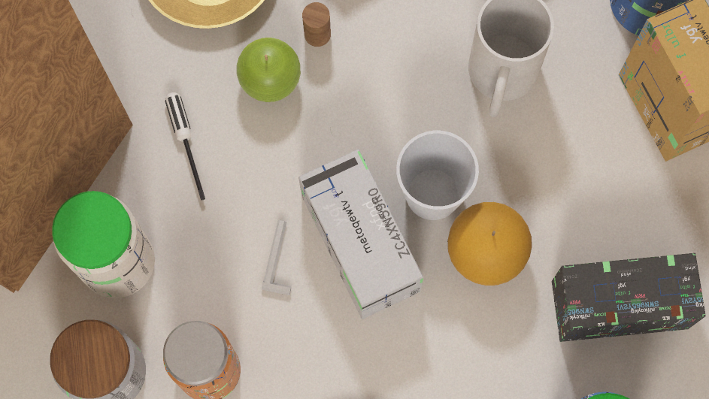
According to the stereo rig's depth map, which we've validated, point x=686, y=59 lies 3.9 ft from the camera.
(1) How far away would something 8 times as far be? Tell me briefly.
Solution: It works out to 31.2 ft.
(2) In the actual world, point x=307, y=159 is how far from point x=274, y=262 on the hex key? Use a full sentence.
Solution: Taking depth into account, point x=274, y=262 on the hex key and point x=307, y=159 are 0.3 ft apart.
